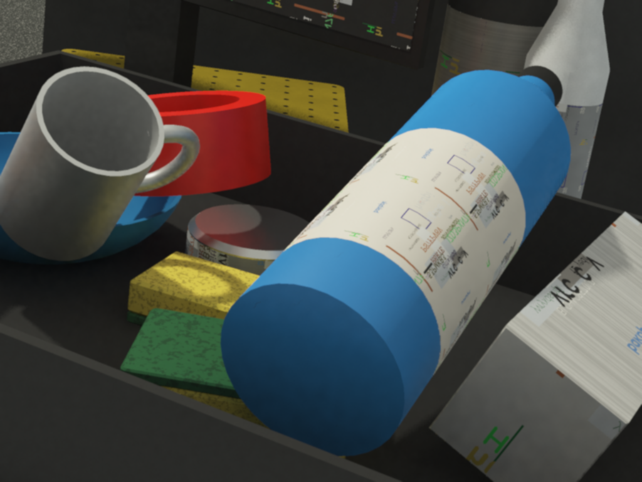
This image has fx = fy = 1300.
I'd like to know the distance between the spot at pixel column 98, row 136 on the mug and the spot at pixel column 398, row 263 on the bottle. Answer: 25.5 cm
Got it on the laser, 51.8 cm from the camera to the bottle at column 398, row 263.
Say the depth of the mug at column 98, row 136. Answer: 69 cm
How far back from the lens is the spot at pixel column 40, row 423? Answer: 51.9 cm
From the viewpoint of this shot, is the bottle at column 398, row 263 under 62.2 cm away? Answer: Yes
